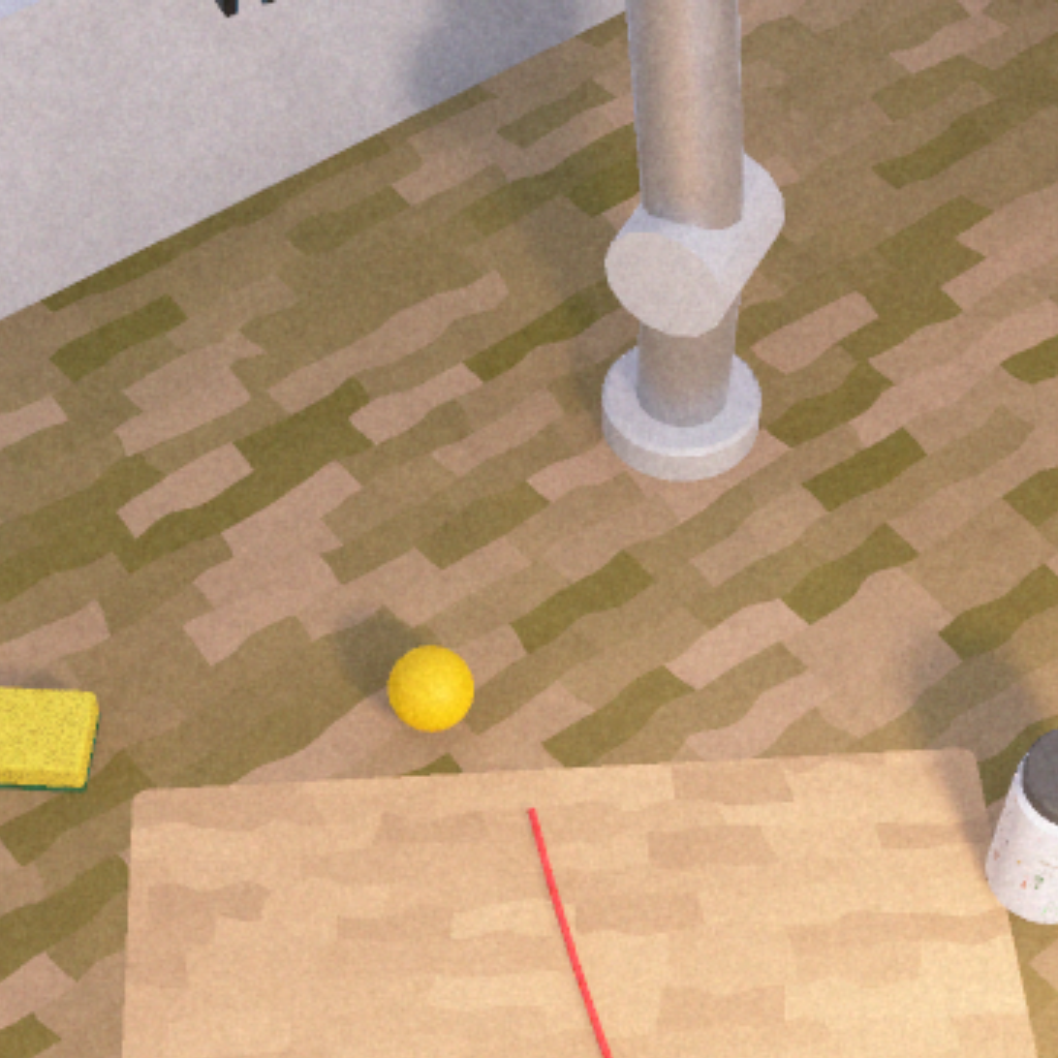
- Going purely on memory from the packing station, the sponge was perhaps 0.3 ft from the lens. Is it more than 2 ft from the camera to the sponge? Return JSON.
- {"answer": true}
